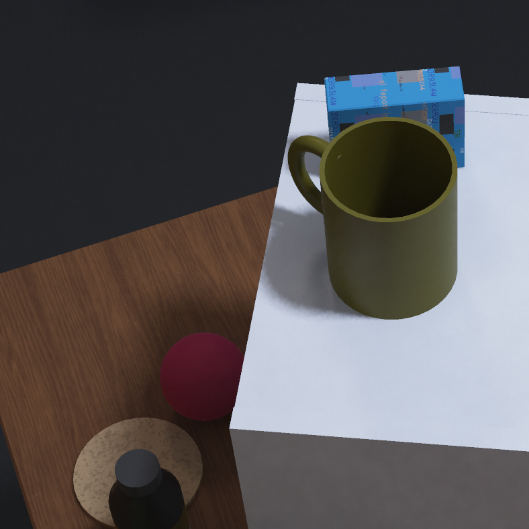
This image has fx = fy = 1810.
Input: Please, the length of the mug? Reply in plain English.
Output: The span of the mug along its longest direction is 12 centimeters.
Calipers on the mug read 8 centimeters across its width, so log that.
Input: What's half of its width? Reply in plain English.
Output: That comes to 4 centimeters.
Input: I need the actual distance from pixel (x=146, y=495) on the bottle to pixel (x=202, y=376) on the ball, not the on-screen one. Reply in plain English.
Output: The segment joining pixel (x=146, y=495) on the bottle and pixel (x=202, y=376) on the ball has a length of 14.4 centimeters.
